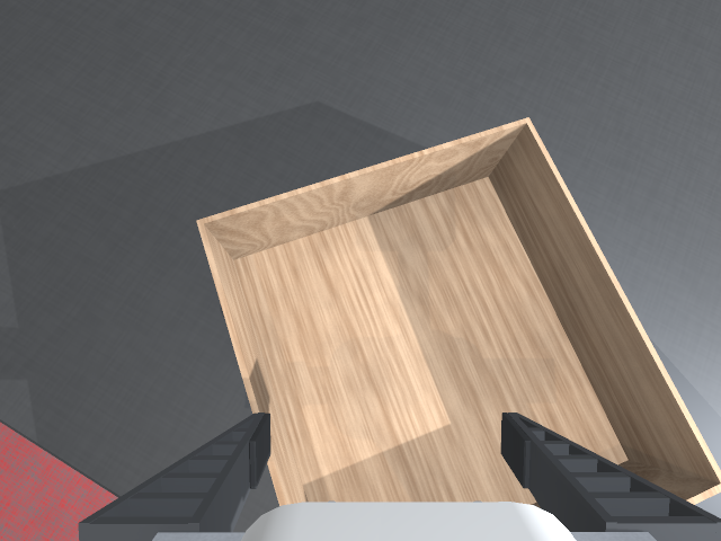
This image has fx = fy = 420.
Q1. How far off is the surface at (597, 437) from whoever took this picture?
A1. 249 mm

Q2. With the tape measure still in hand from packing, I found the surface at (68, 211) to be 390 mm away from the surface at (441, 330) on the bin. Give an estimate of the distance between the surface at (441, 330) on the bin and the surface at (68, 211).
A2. 390 mm

